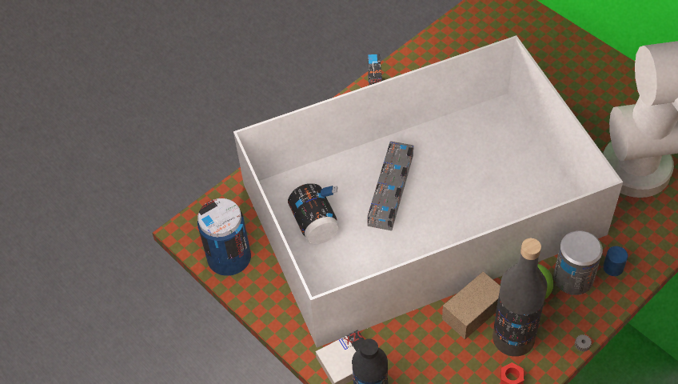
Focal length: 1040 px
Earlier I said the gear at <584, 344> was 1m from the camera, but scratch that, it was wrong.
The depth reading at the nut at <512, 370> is 1.8m.
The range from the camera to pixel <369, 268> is 2m.
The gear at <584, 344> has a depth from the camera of 1.8m.
